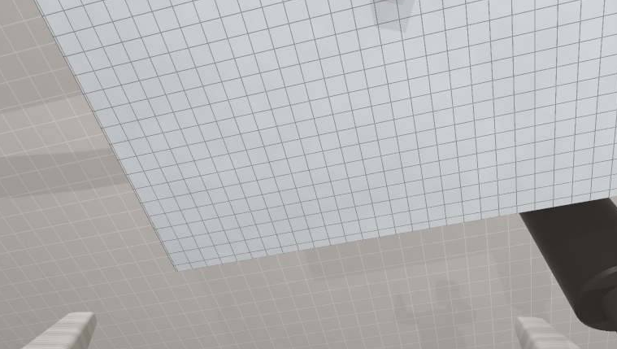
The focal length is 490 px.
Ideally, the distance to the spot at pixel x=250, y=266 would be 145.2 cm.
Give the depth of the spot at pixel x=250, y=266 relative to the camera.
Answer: 128.8 cm
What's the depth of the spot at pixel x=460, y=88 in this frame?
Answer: 36.4 cm
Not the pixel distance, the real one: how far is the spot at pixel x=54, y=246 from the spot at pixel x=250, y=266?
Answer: 50.7 cm
